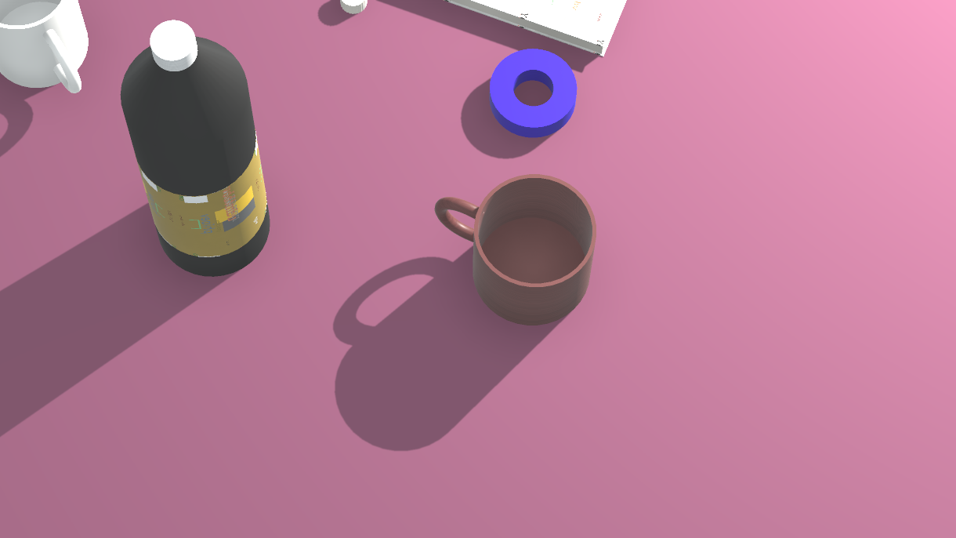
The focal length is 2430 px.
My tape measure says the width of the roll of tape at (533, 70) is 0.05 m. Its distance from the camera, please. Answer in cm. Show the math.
True size = 5.0 cm (from the question)
Edges: (490, 90), (576, 95)
Size in the image = √((576 − 490)² + (95 − 90)²) = 86 px
Distance from the camera = focal length × true size ÷ size in the image = 2430 × 5.0 ÷ 86 = 141.3 cm
